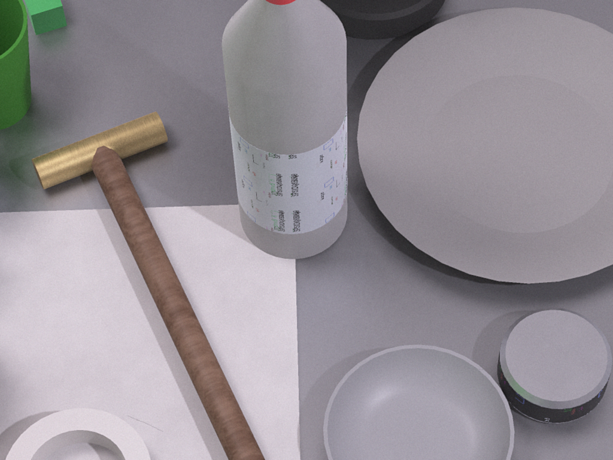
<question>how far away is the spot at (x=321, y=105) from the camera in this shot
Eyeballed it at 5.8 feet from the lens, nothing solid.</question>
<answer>4.1 feet</answer>
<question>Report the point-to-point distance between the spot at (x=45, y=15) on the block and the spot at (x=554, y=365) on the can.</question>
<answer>1.8 feet</answer>
